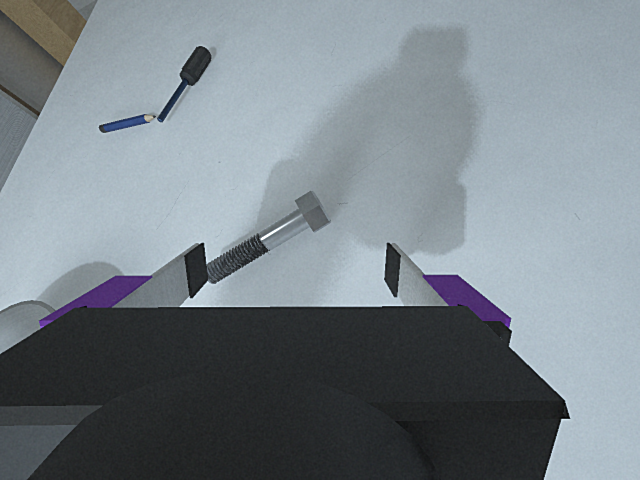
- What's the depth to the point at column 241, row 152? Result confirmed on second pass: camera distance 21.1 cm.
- 21.1 cm
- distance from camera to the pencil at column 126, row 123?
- 27.6 cm
